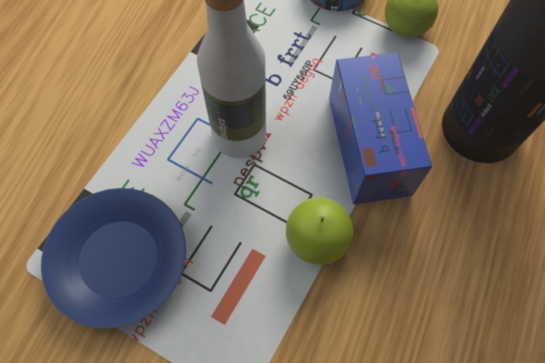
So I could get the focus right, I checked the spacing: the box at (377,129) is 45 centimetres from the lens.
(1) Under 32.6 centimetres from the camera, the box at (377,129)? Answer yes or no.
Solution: no
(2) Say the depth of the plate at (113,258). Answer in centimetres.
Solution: 46.8 centimetres
